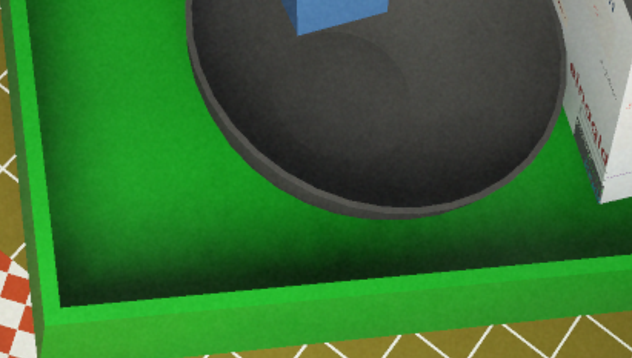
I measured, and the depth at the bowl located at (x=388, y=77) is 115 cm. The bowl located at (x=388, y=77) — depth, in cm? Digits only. 115
